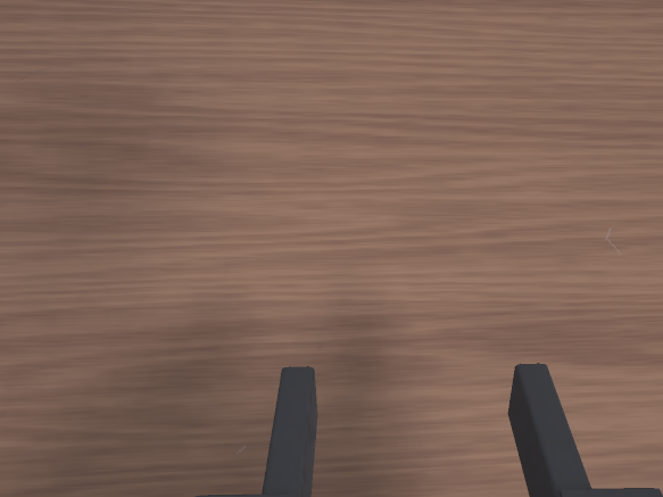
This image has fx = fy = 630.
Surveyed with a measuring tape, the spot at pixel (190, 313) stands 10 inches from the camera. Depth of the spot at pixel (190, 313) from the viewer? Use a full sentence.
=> The range from the camera to the spot at pixel (190, 313) is 10 inches.
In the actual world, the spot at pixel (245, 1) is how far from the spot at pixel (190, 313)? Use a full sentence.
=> A straight line from the spot at pixel (245, 1) to the spot at pixel (190, 313) would be 6 inches long.
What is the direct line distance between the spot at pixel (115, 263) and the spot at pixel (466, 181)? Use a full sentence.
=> Measured point to point, the spot at pixel (115, 263) and the spot at pixel (466, 181) are 6 inches apart.
